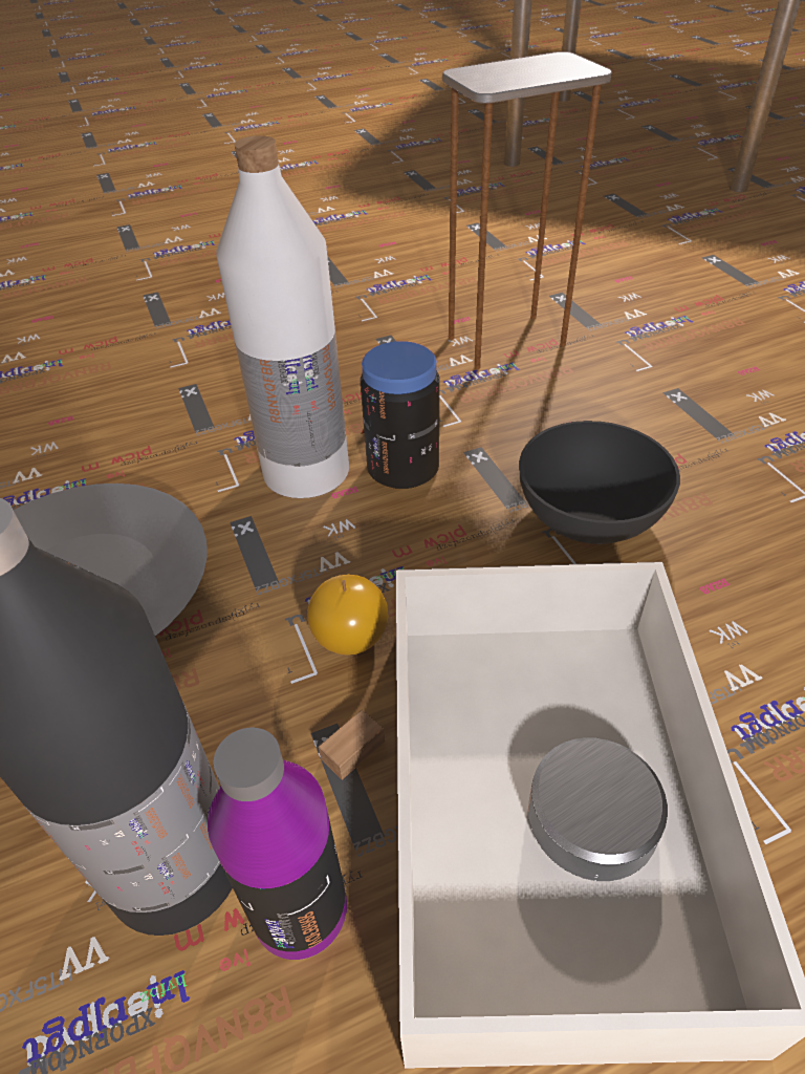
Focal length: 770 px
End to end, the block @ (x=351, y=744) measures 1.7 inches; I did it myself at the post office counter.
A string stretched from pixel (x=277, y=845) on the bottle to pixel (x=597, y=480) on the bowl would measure 19 inches.
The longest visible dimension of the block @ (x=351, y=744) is 1.7 inches.
